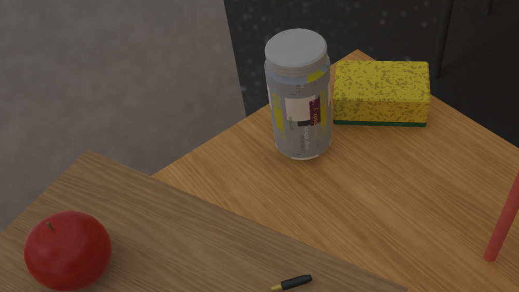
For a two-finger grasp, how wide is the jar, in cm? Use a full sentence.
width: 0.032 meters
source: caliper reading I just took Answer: In reality, the jar is 3.2 cm wide.
